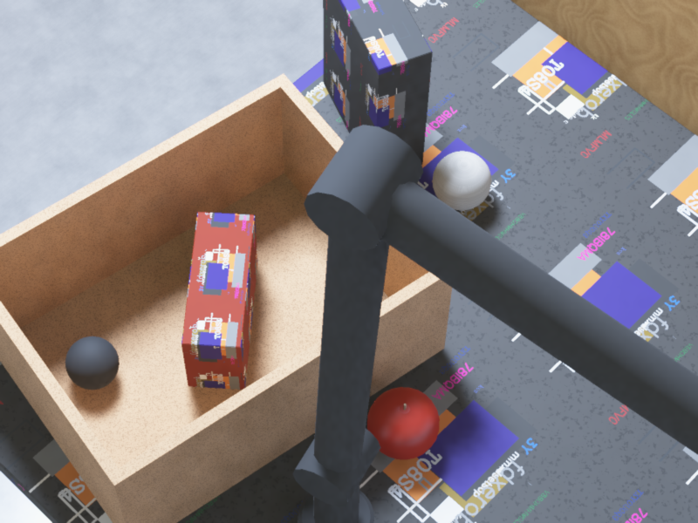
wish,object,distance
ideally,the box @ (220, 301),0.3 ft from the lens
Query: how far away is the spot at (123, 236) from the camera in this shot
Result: 6 ft
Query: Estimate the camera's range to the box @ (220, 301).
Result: 5.7 ft
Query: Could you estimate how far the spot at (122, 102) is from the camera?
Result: 9.9 ft
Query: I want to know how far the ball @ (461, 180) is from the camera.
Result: 6.2 ft
